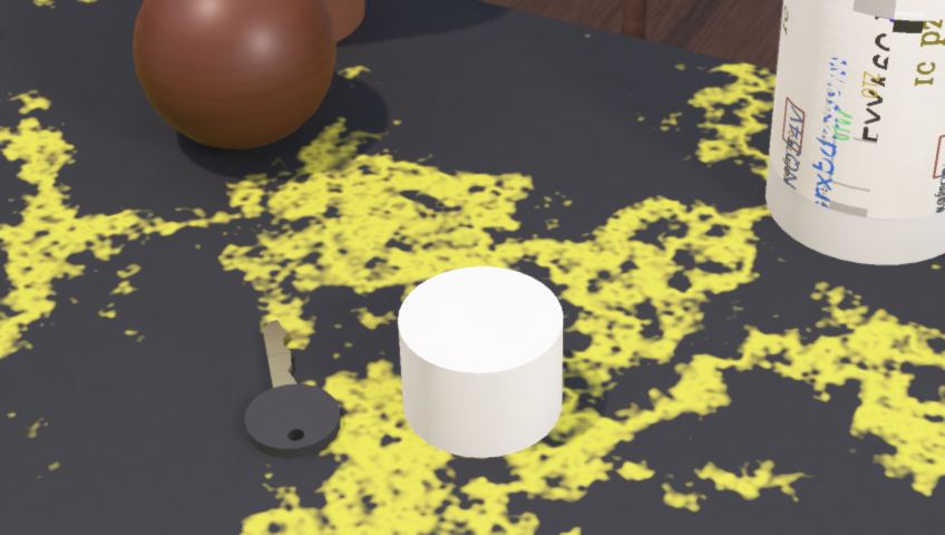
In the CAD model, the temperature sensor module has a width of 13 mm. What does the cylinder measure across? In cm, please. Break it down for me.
Distance ≈ 43.4 cm
Edge pixels: (401, 362), (562, 362)
Apparent size = 562 - 401 = 161 px
Focal length ≈ 1880 px
Real size = distance × apparent size / focal length = 43.4 × 161 / 1880 = 3.7 cm
